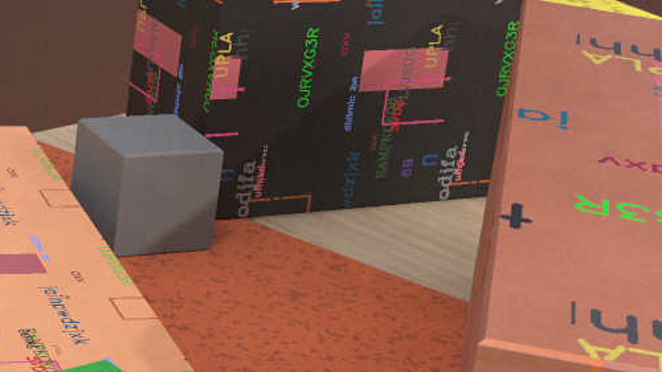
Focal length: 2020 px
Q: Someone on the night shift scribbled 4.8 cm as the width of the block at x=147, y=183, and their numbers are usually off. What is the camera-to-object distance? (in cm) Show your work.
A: True span ≈ 3.5 cm
Edge pixels: (70, 189), (218, 182)
Span in the image = sqrt((218 - 70)^2 + (189 - 182)^2) = 148 px
Depth = focal length * true span / span in the image = 2020 * 3.5 / 148 = 47.8 cm
